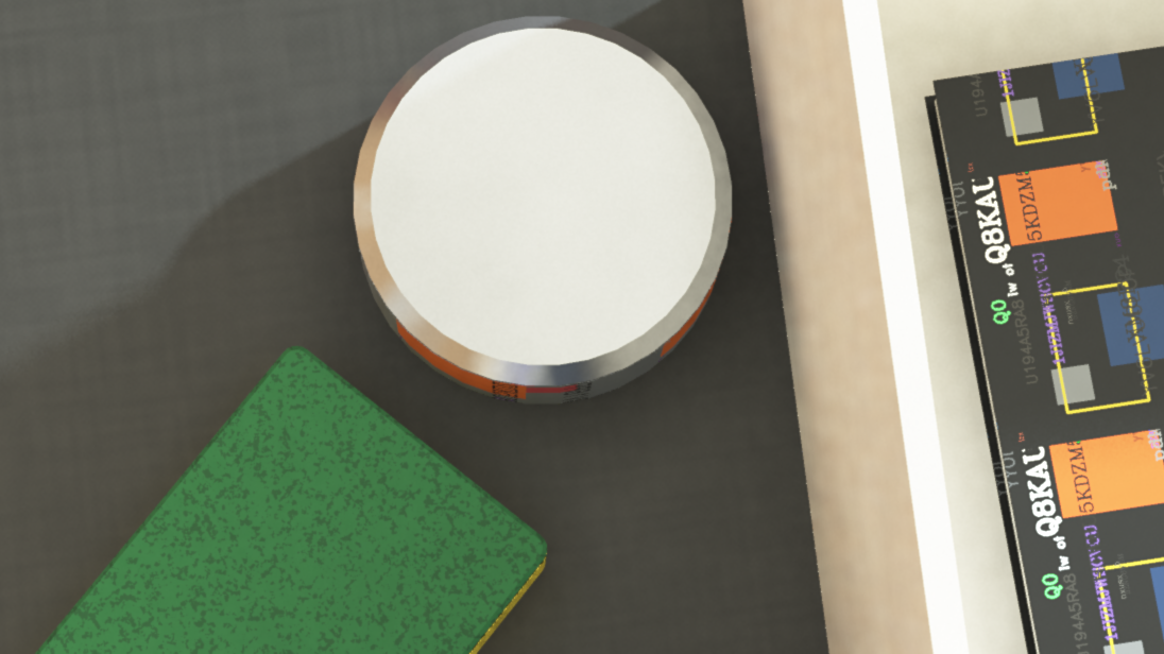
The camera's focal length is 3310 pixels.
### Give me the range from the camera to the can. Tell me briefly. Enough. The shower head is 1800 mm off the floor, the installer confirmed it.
It's roughly 736 mm from the lens.

